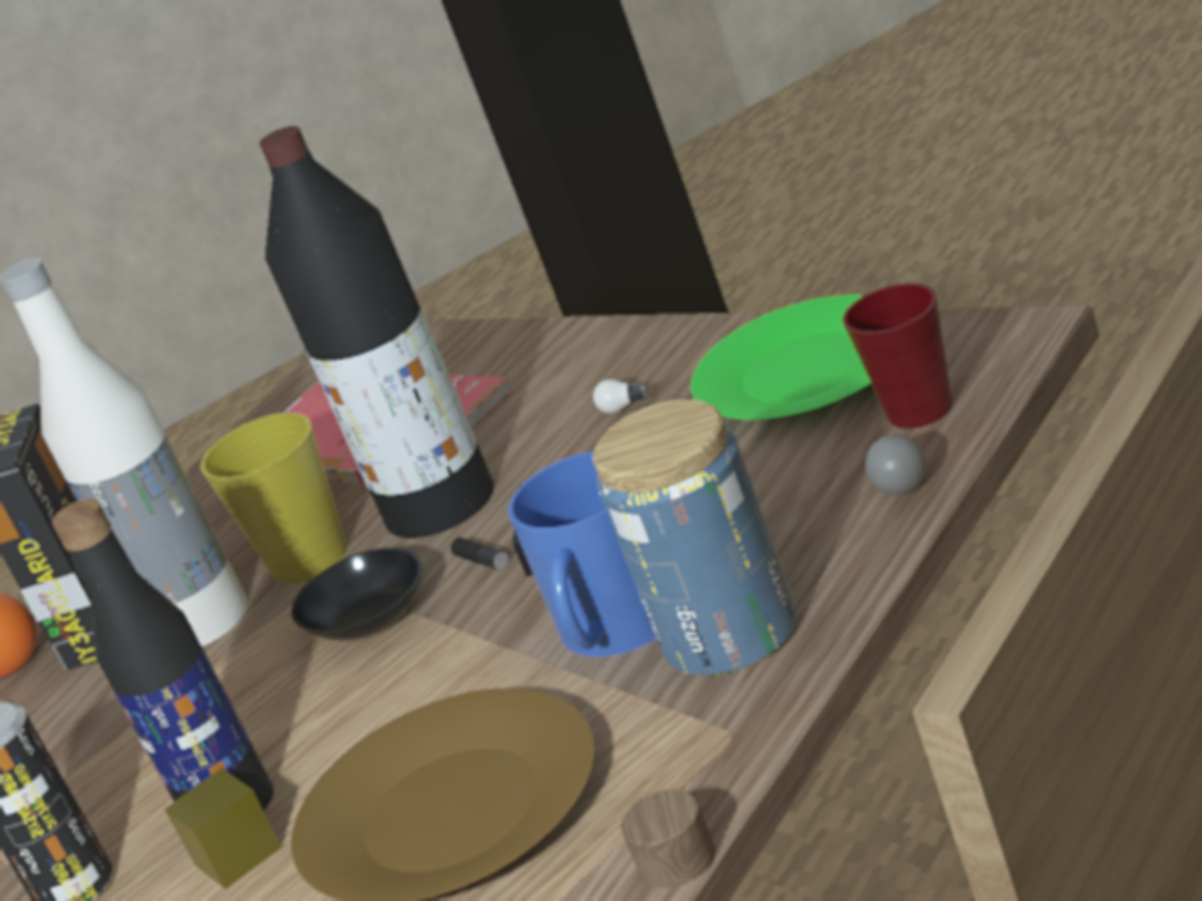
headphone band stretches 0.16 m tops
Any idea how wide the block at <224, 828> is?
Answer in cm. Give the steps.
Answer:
Distance from the camera ≈ 139.5 cm
Endpoints: (189, 853), (257, 804)
Apparent span = √((257 − 189)² + (853 − 804)²) = 84 px
Focal length ≈ 2290 px
Actual span = distance from the camera × apparent span ÷ focal length = 139.5 × 84 ÷ 2290 = 5.1 cm
